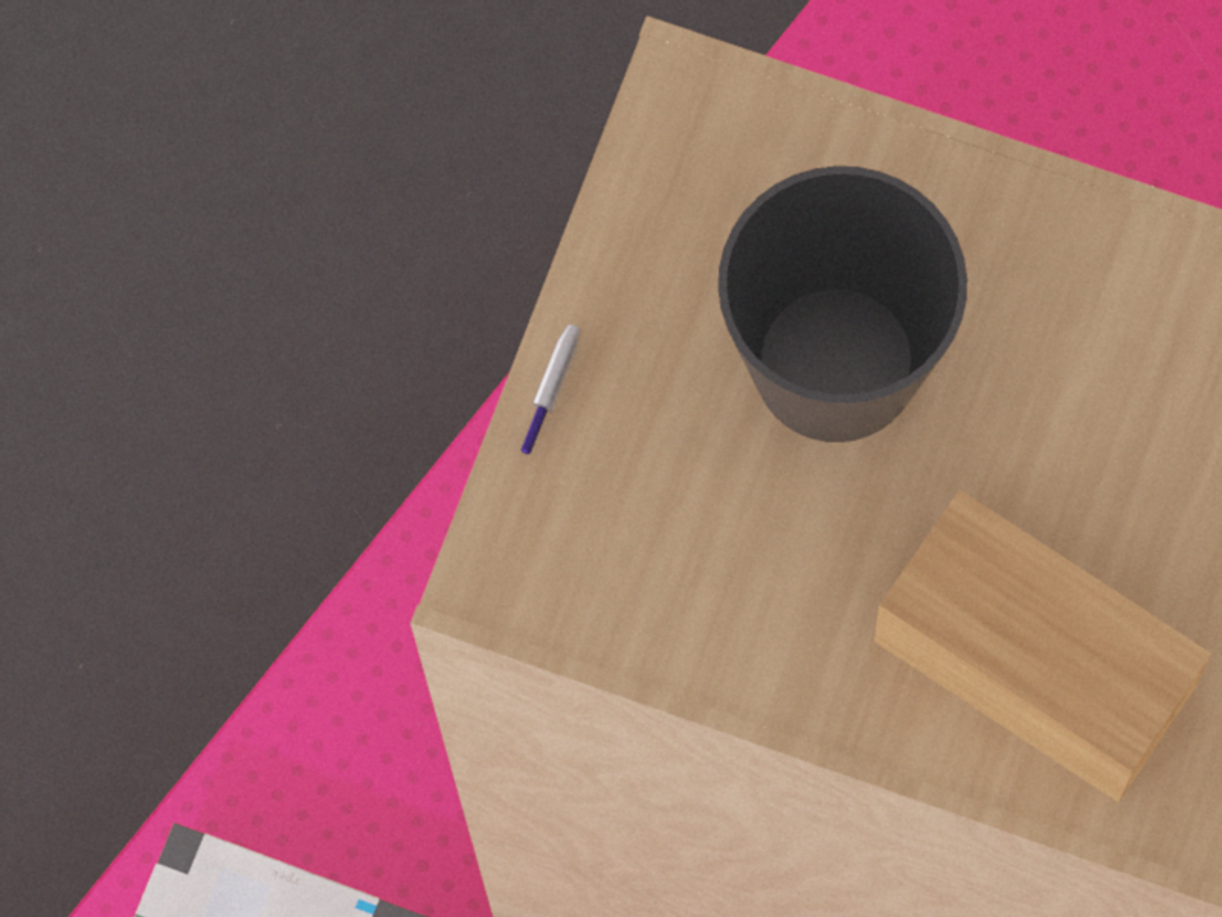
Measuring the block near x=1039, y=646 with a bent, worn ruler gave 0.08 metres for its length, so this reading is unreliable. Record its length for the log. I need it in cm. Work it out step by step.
Depth ~ 149.3 cm
Edge pixels: (910, 560), (1166, 729)
Apparent size = sqrt((1166 - 910)**2 + (729 - 560)**2) = 307 px
Focal length ~ 4370 px
Real size = depth * apparent size / focal length = 149.3 * 307 / 4370 = 10.5 cm
